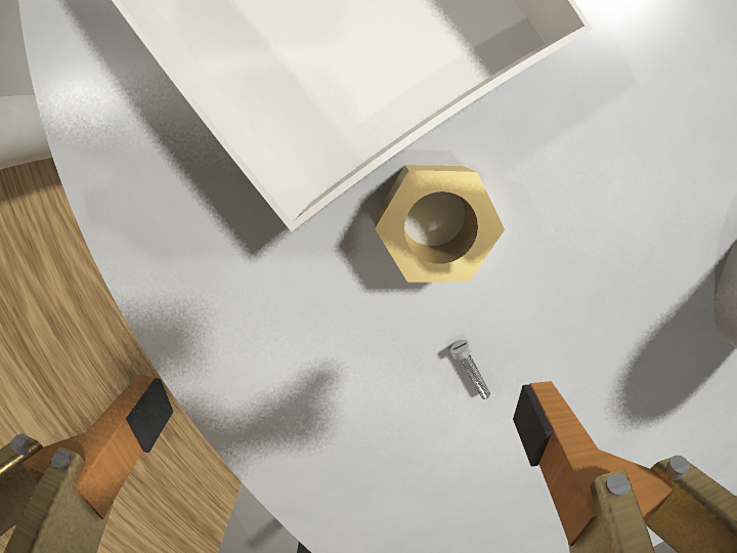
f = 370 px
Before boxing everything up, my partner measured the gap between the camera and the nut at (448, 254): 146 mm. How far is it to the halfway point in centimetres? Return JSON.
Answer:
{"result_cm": 7.3}
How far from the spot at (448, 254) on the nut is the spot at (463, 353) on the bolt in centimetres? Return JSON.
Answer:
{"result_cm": 5.2}
